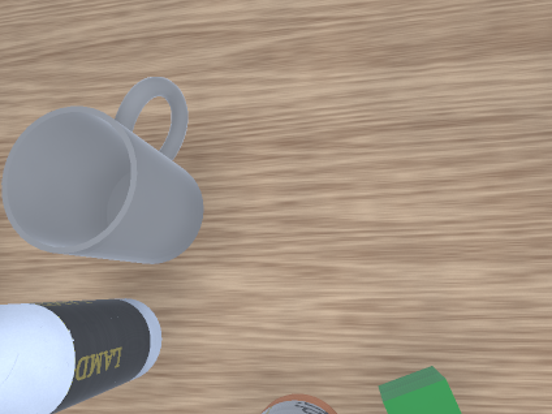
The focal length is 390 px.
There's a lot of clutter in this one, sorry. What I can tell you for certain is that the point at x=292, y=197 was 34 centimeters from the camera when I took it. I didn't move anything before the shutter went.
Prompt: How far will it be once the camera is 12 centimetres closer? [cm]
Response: 22 centimetres

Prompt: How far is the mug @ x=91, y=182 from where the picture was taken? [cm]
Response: About 33.8 centimetres

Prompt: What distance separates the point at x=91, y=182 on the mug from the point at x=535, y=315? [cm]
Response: About 37.1 centimetres

